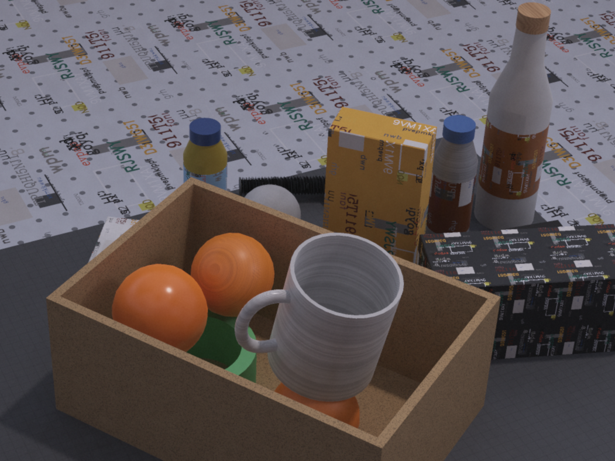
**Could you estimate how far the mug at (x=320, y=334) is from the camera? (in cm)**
106 cm

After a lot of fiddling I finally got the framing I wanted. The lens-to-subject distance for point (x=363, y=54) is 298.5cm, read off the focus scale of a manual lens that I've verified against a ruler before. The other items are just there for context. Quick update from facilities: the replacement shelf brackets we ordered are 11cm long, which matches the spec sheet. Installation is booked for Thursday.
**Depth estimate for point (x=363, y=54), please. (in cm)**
298.5 cm

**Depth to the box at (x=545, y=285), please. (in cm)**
122.3 cm

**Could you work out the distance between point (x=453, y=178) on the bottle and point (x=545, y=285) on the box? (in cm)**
16.9 cm

